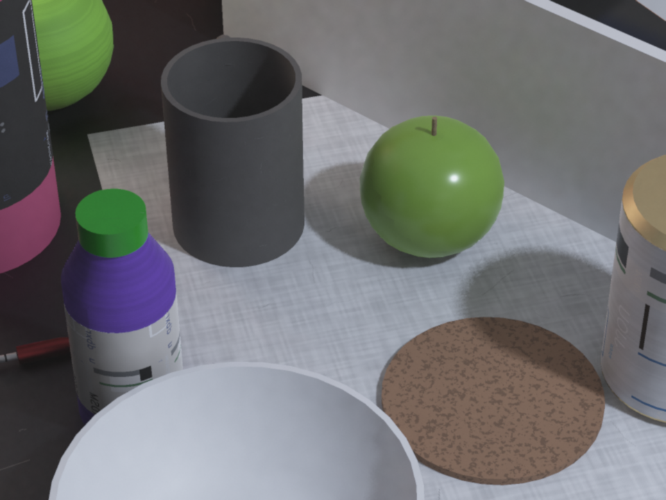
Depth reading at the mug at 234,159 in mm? Close to 885 mm.
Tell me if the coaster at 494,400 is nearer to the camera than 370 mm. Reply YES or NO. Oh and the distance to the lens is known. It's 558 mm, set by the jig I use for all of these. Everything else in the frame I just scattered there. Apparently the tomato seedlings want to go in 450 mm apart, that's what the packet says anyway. NO
